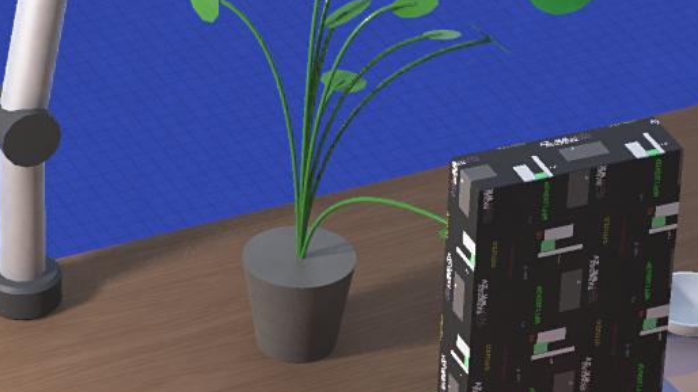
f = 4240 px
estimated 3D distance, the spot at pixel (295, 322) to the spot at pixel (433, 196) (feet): 1.1
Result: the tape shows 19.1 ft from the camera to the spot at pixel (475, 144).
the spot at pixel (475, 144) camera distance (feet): 19.1
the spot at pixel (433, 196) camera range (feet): 13.3
